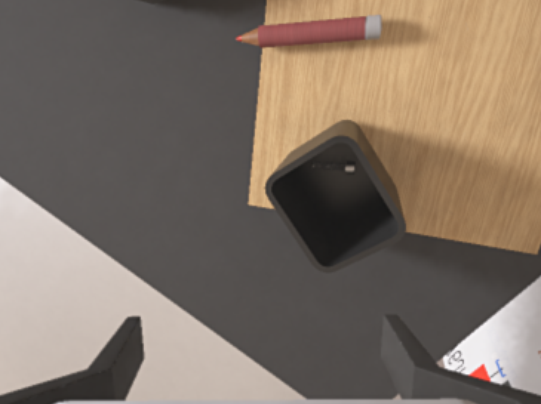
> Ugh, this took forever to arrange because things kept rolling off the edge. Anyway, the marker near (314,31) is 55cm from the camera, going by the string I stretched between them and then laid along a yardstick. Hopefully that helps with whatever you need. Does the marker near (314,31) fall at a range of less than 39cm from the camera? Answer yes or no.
No.
